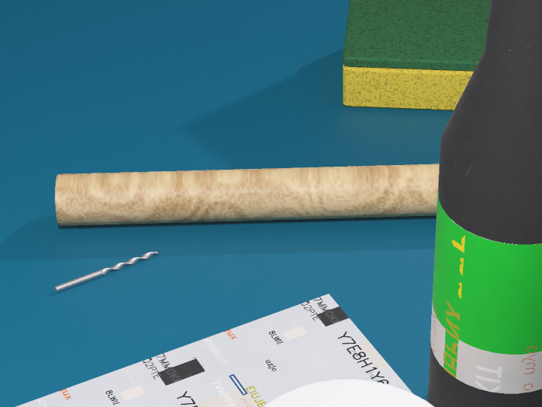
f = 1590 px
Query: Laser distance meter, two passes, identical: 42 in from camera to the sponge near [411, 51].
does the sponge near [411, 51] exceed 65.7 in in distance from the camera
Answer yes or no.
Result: no
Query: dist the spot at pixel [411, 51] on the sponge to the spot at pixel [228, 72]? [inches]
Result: 5.4 in
